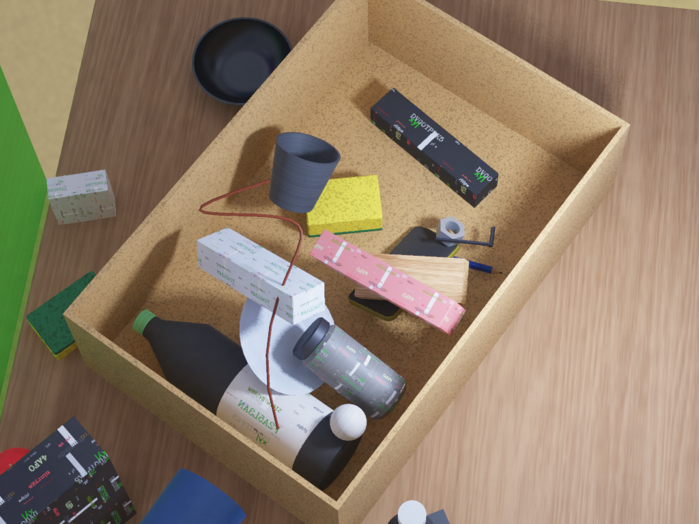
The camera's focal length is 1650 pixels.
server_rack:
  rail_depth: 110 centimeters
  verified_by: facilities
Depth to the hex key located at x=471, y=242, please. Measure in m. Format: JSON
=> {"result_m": 2.08}
